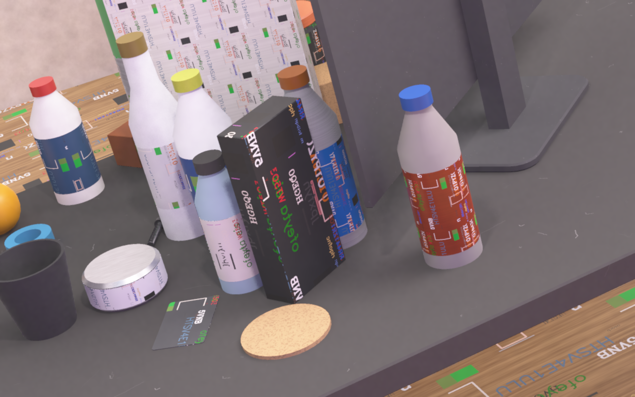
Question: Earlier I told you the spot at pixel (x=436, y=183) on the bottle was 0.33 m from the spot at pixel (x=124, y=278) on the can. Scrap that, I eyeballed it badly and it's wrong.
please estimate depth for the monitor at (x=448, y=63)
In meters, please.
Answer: 1.58 m.

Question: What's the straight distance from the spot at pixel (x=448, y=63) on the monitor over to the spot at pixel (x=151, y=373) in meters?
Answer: 0.46 m.

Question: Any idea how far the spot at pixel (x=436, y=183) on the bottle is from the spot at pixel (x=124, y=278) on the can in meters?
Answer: 0.34 m.

